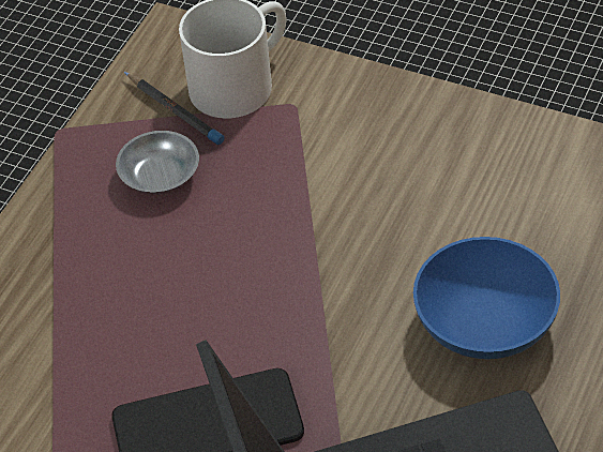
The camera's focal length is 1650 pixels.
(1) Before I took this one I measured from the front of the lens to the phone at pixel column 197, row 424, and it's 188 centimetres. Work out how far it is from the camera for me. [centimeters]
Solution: 188
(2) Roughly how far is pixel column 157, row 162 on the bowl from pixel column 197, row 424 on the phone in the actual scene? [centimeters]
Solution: 42
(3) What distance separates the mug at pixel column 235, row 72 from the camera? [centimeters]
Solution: 215
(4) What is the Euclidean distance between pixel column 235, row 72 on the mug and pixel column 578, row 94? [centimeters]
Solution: 148
